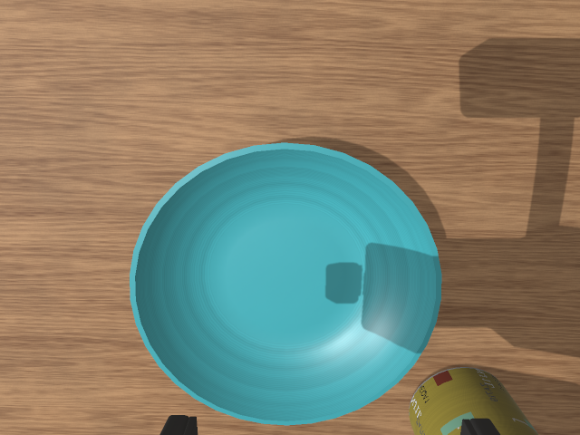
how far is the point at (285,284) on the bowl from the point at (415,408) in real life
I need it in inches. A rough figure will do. about 5 in
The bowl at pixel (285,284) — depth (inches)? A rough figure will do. about 10 in
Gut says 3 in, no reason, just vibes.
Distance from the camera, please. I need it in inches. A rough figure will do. about 10 in
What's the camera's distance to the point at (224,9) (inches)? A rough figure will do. about 8 in
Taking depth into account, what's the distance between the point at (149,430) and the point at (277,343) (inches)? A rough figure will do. about 5 in
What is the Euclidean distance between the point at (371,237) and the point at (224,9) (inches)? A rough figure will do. about 6 in
